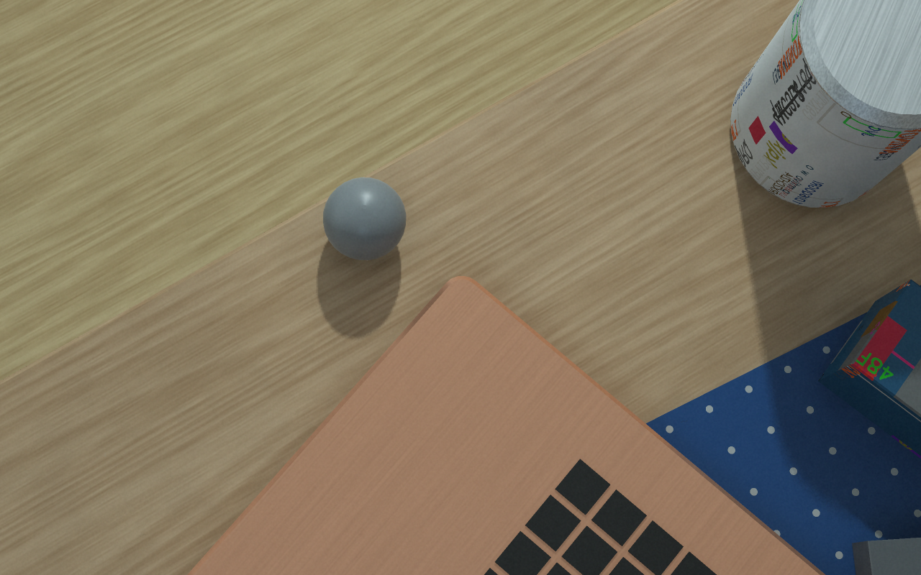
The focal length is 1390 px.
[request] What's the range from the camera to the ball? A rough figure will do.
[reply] About 56 cm.
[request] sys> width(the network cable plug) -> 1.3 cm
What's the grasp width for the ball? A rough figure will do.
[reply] Around 3 cm, I'd say.
